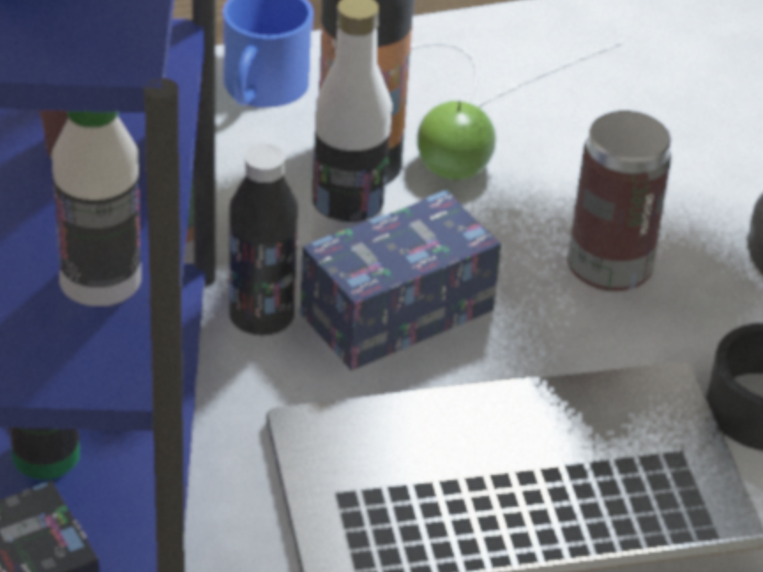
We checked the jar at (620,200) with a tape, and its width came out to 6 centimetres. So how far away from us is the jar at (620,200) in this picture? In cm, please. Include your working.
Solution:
Real span ≈ 6.0 cm (from the question)
Edges: (576, 193), (663, 207)
Span in the image = sqrt((663 - 576)^2 + (207 - 193)^2) = 88 px
Focal length ≈ 2160 px
Distance from the camera = focal length * real span / span in the image = 2160 * 6.0 / 88 = 147.3 cm
